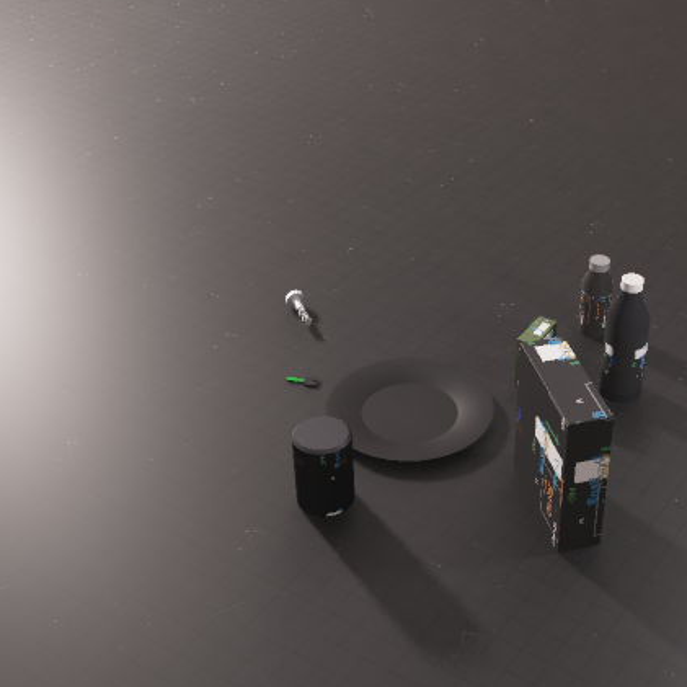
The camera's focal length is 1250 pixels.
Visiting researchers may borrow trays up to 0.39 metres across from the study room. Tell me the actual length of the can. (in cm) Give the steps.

Distance ≈ 156.4 cm
Endpoints: (320, 416), (326, 516)
Size in the image = √((326 − 320)² + (516 − 416)²) = 100 px
Actual size = distance × size in the image ÷ focal length = 156.4 × 100 ÷ 1250 = 12.5 cm
